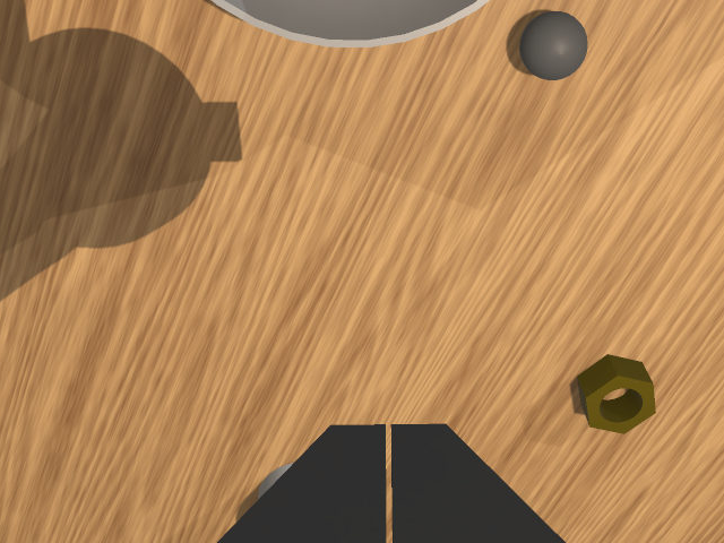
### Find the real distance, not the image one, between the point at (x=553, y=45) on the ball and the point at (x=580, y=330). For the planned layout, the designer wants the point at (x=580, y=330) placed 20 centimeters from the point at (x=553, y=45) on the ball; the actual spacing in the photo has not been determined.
17.8 centimeters.

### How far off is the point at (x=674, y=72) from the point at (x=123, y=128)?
26.4 centimeters.

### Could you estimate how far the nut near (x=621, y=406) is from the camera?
50.2 centimeters.

